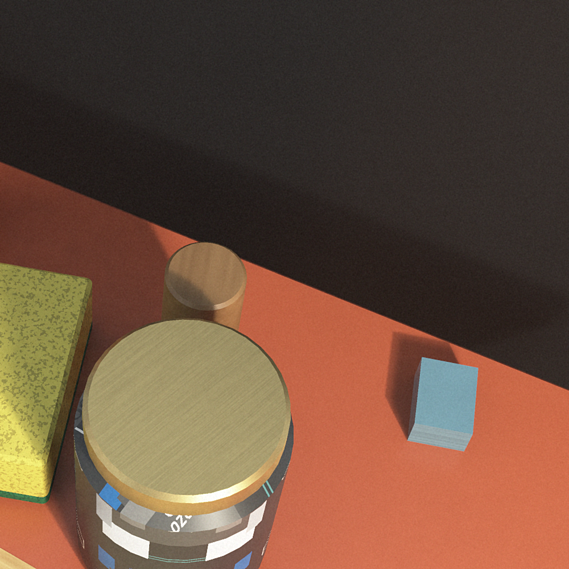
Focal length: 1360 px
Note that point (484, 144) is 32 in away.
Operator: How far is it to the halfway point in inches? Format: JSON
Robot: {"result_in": 16}
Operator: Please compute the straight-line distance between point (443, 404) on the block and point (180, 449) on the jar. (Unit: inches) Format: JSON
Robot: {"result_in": 7}
